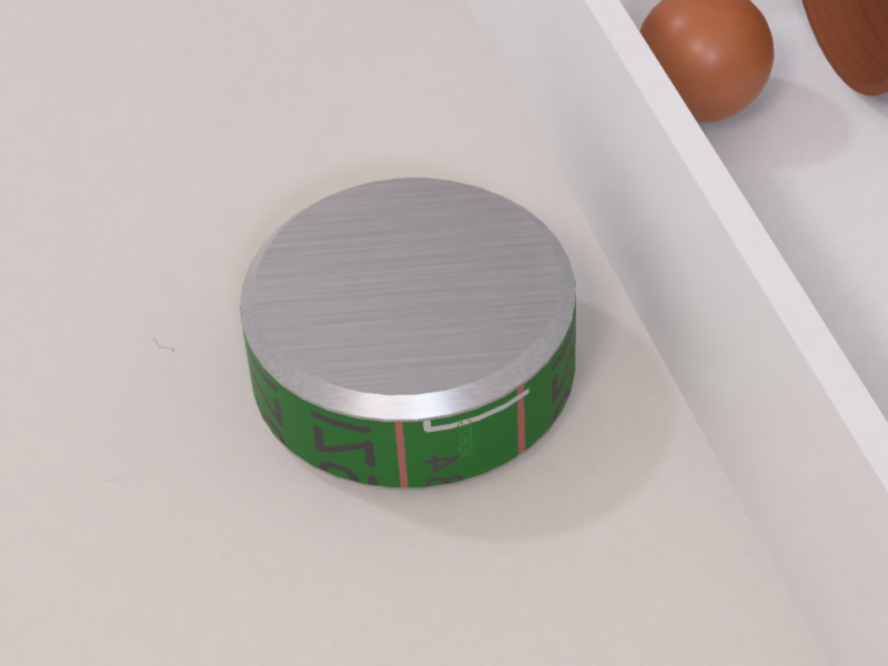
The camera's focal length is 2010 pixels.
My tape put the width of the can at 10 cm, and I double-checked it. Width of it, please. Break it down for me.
Real size = 10.0 cm (given)
There's nothing to calculate: the width is 10.0 cm.
